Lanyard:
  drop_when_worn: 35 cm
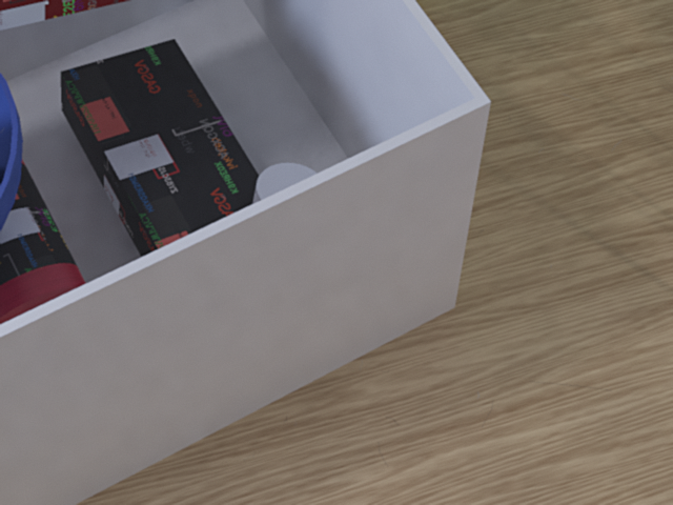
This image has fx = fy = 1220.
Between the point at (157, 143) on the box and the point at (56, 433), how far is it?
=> about 21.6 cm
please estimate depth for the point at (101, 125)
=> about 75.5 cm
